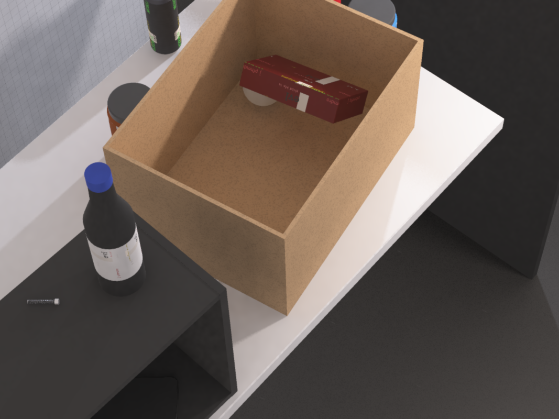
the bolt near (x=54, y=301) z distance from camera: 1.69 meters
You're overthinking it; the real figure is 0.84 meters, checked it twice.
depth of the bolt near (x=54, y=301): 0.84 meters
